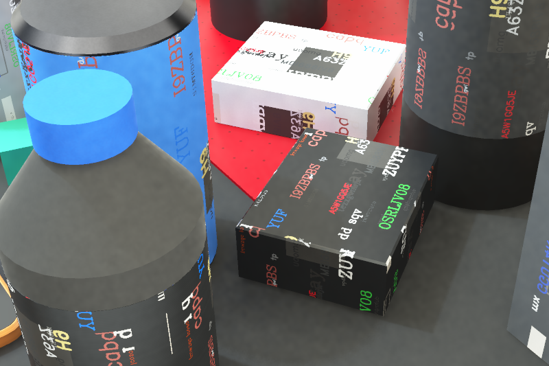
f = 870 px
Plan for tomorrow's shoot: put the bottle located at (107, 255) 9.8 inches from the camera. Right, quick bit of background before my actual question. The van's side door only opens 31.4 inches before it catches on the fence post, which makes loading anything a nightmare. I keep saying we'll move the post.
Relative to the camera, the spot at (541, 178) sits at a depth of 11.6 inches.
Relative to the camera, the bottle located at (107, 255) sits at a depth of 9.6 inches.
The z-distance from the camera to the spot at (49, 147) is 9.4 inches.
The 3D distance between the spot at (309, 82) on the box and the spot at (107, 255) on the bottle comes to 8.8 inches.
